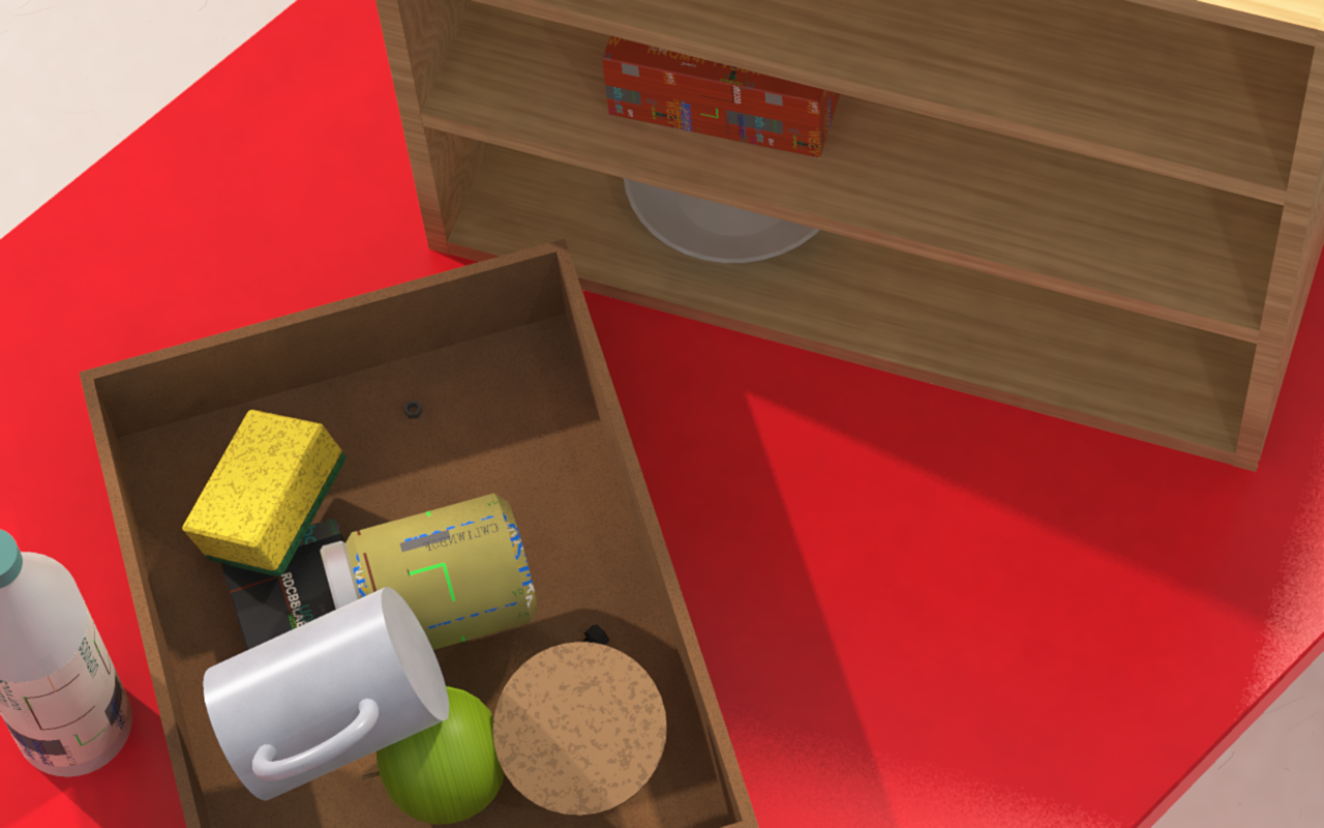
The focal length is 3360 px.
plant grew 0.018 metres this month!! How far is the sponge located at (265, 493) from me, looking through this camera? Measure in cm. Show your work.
Physical size: about 9.5 cm
Endpoints: (225, 564), (304, 420)
Size in the image = sqrt((304 - 225)^2 + (564 - 420)^2) = 164 px
Depth = focal length * physical size / size in the image = 3360 * 9.5 / 164 = 194.6 cm
